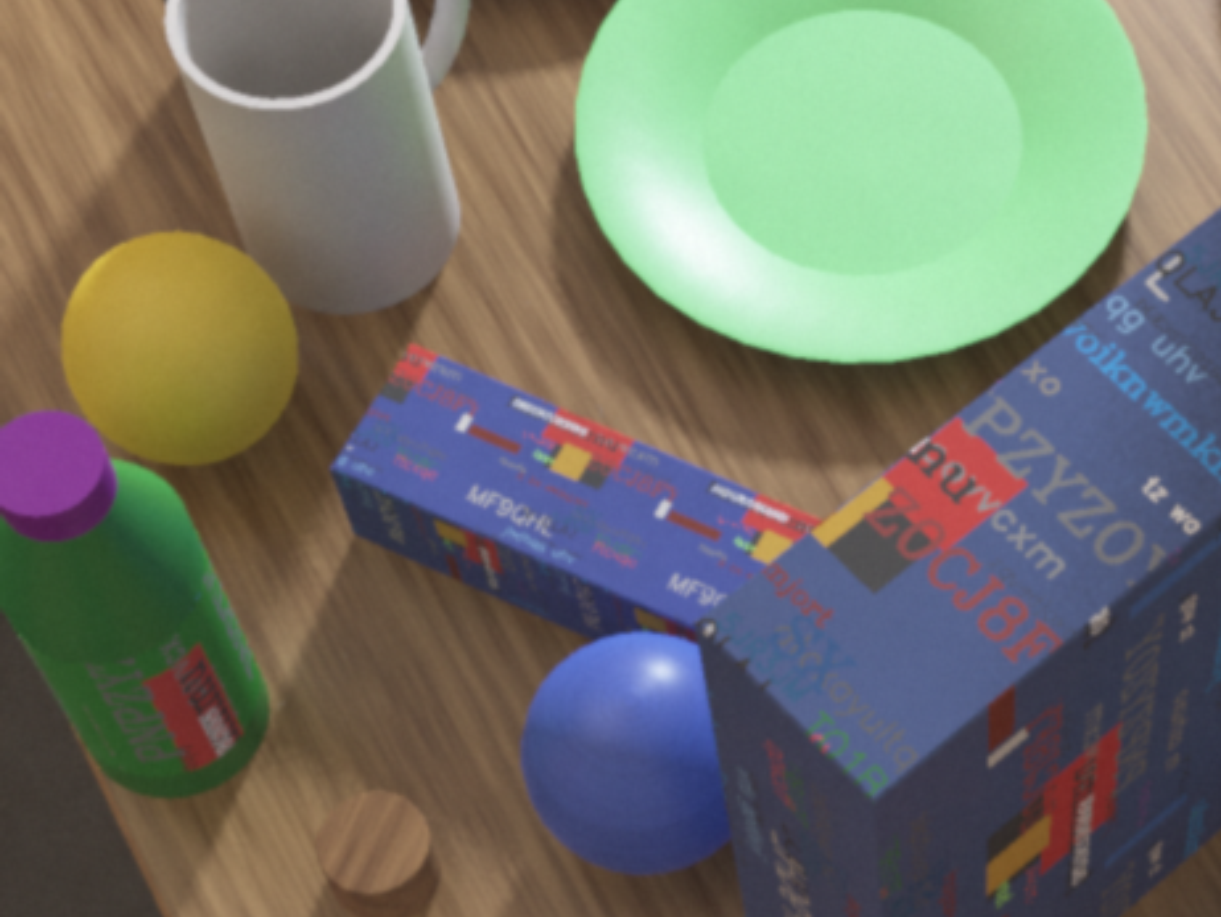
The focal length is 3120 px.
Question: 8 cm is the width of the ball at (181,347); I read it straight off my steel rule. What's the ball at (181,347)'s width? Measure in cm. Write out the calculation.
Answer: True size = 8.0 cm (your figure)
There's nothing to calculate: the width is 8.0 cm.
